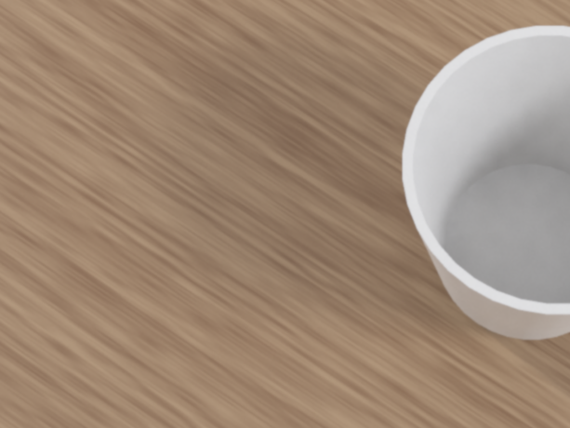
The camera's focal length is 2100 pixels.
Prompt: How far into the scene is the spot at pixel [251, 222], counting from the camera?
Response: 690mm.

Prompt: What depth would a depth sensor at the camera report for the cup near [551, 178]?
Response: 688mm.

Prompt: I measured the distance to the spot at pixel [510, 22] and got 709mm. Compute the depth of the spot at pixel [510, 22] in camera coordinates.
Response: 709mm.

